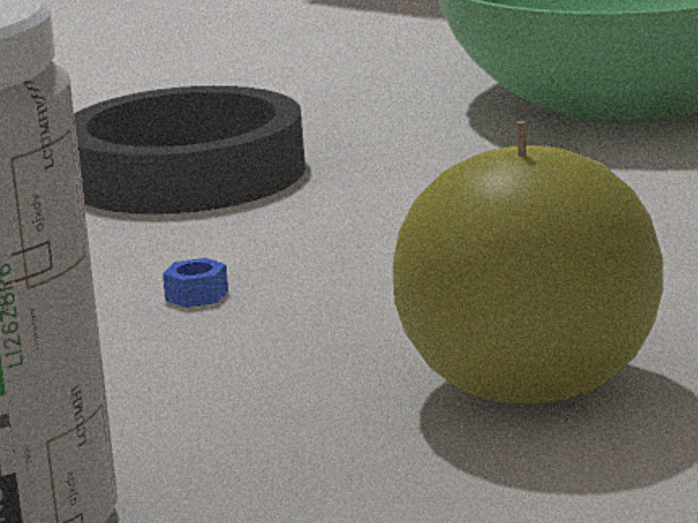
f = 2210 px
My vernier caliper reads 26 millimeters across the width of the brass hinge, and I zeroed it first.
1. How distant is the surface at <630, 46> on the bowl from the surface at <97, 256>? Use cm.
22.7
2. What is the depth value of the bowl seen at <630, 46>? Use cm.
86.9
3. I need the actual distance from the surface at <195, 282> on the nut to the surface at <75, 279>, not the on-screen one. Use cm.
18.5
